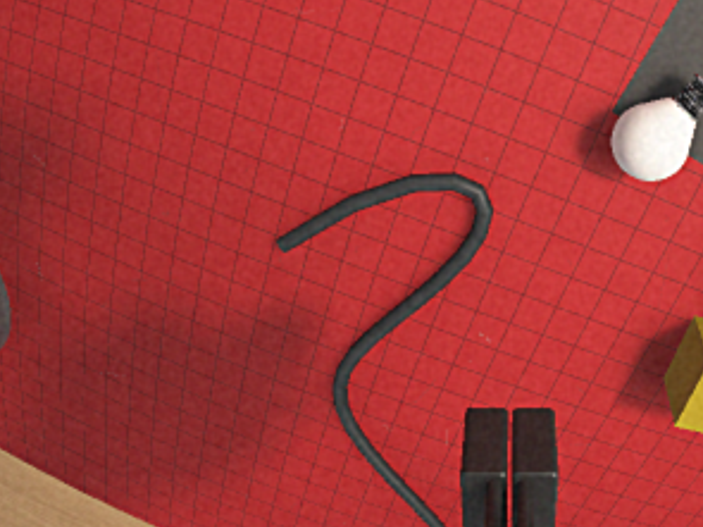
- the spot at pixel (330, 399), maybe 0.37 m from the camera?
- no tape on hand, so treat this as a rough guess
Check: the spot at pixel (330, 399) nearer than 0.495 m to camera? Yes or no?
Yes.
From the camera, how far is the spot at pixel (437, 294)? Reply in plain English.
The z-distance from the camera to the spot at pixel (437, 294) is 0.272 m.
